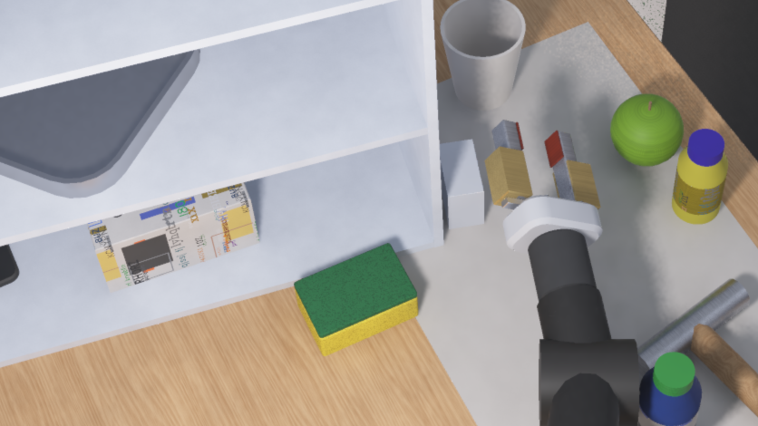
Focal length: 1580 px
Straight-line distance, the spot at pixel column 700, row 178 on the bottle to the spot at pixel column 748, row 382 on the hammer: 0.18 metres.
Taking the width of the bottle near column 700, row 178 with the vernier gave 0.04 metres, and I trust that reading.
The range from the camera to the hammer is 1.23 metres.
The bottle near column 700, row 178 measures 0.04 metres across.
